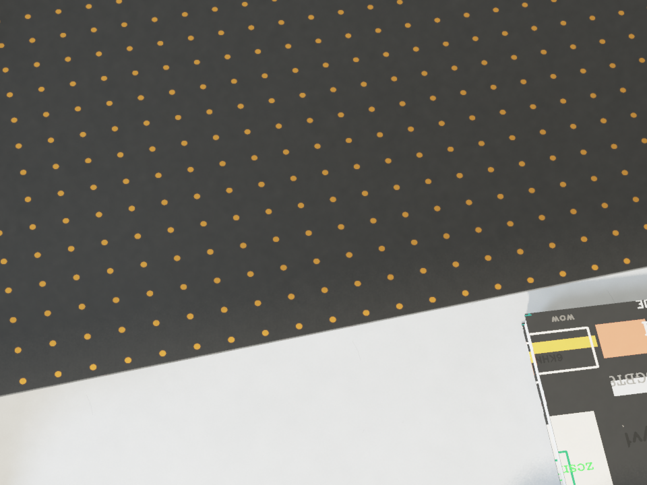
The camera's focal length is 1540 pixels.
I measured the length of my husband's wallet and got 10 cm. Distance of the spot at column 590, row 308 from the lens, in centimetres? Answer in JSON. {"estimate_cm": 103.3}
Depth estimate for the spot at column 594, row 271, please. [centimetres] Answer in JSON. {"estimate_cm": 201.8}
